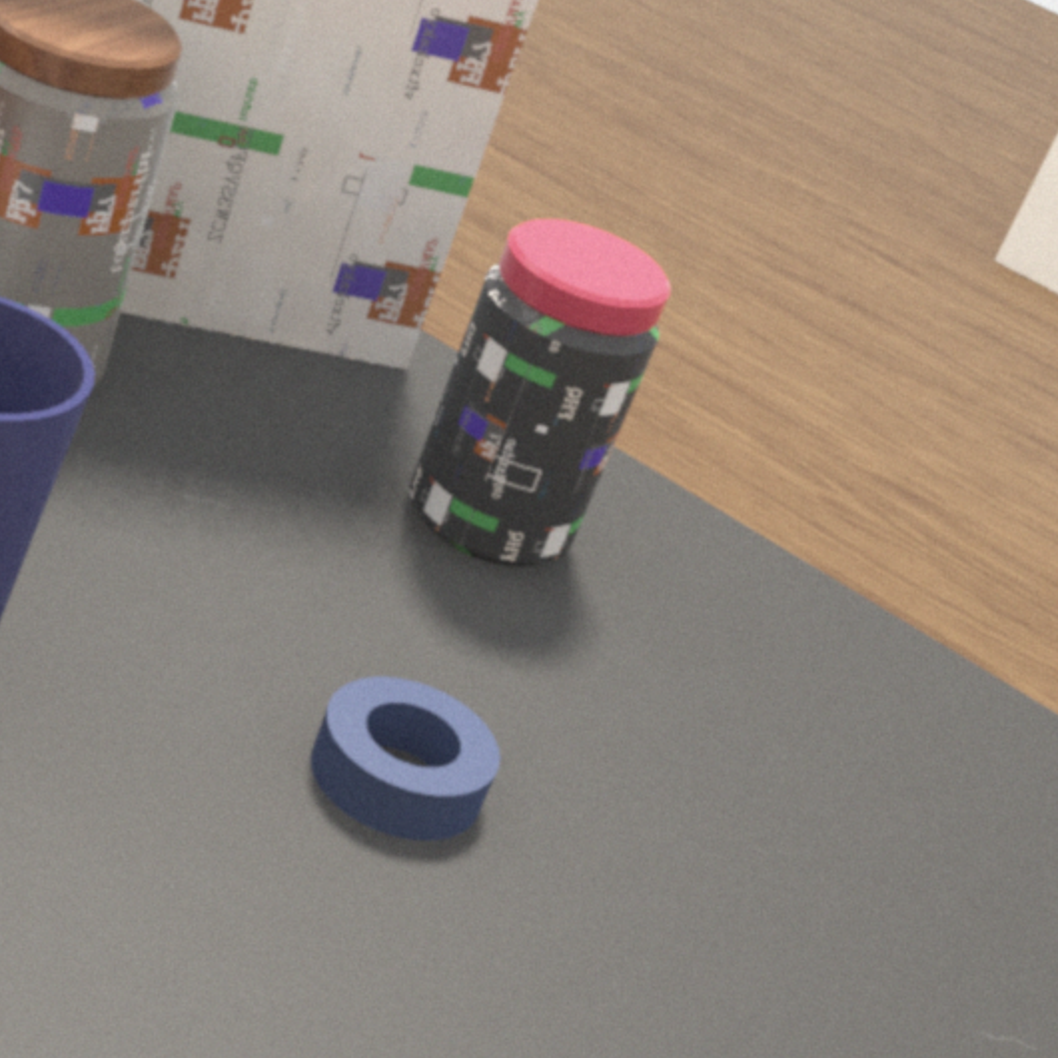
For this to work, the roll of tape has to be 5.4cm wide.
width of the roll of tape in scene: 5.6cm
